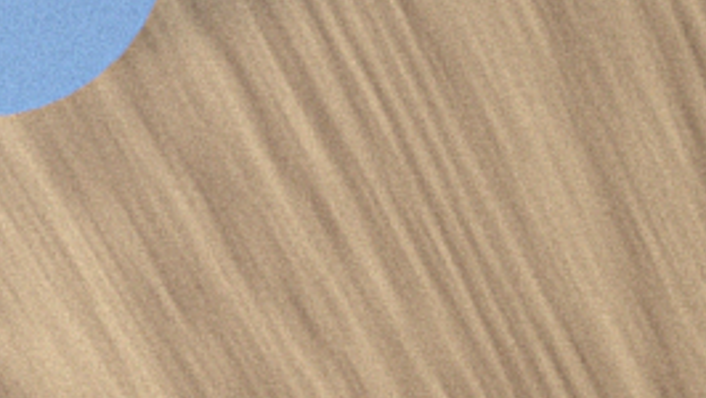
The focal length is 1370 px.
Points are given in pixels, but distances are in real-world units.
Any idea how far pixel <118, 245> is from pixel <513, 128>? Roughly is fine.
7 cm
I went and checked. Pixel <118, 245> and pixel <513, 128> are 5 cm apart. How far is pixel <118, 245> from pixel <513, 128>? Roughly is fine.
5 cm
